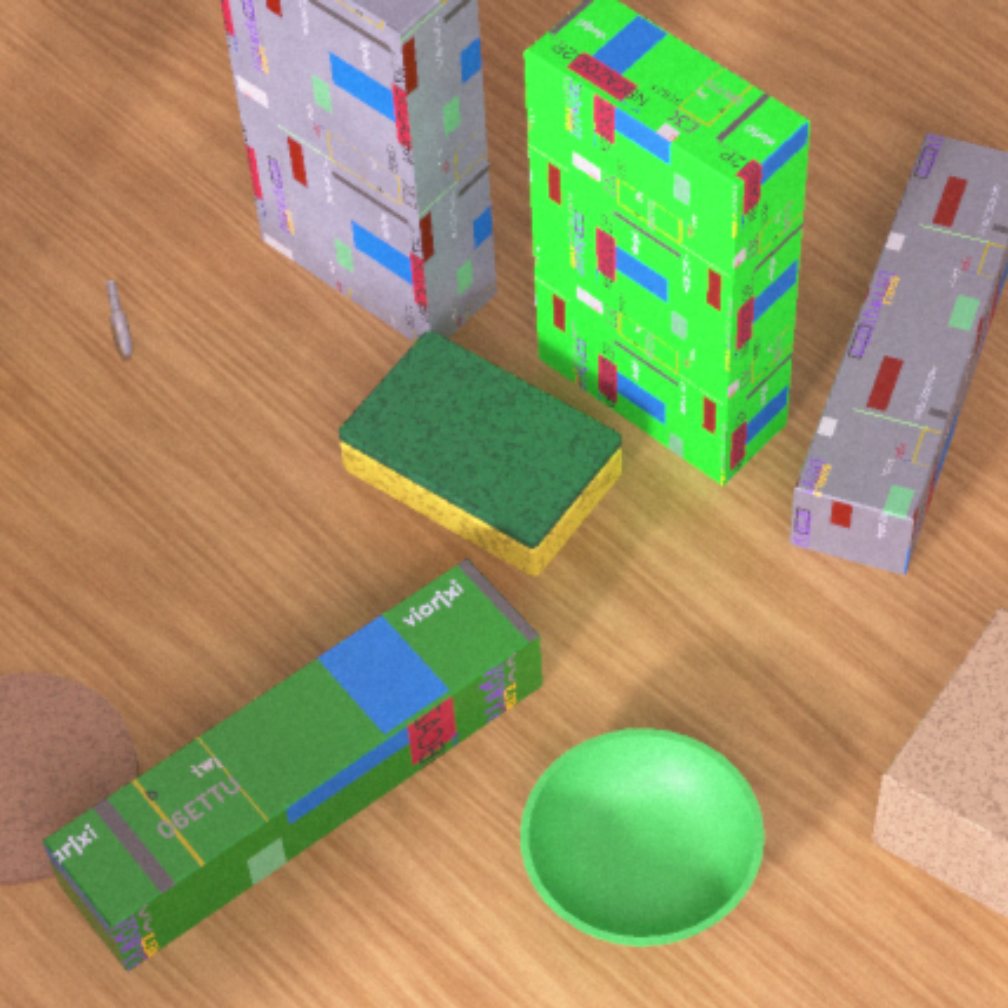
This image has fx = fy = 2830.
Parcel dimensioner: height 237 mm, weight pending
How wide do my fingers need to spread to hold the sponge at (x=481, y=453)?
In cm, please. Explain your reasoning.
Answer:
Depth ≈ 107.0 cm
Opposite edges: (440, 521), (520, 380)
Size in the image = √((520 − 440)² + (521 − 380)²) = 162 px
Real size = depth × size in the image / focal length = 107.0 × 162 / 2830 = 6.1 cm
